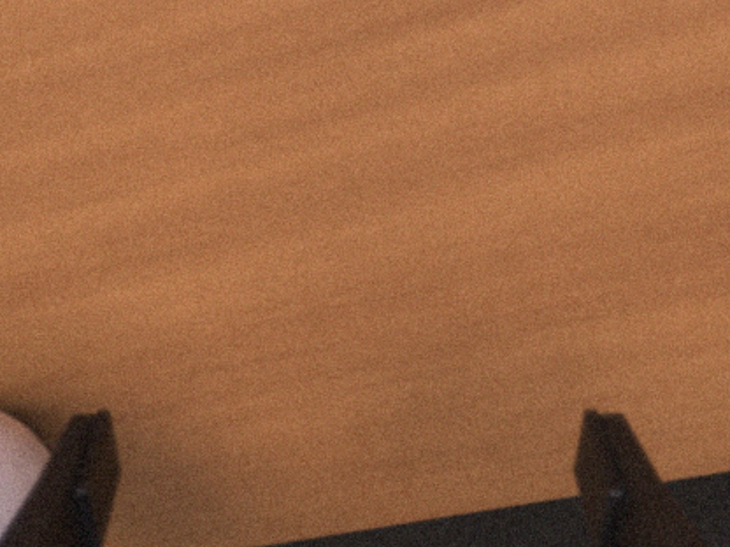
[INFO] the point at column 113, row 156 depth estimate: 5.7 inches
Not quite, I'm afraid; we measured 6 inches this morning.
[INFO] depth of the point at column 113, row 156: 6 inches
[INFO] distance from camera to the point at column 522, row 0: 5.4 inches
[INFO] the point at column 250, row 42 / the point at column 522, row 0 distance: 1.6 inches
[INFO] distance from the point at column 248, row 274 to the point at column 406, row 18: 2.1 inches
